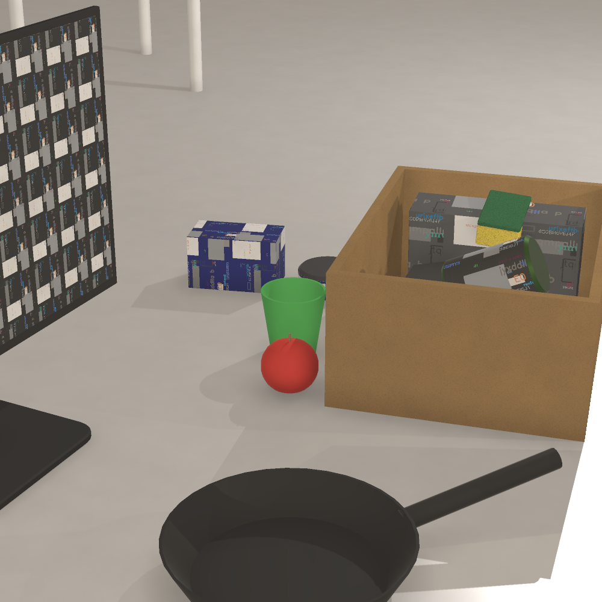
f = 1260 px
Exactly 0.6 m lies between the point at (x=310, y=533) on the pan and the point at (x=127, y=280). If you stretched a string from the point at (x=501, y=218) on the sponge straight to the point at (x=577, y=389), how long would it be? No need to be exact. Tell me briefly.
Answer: 0.3 m
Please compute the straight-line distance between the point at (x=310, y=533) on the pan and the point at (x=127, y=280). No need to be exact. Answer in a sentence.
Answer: No need to estimate: it's 0.6 m.
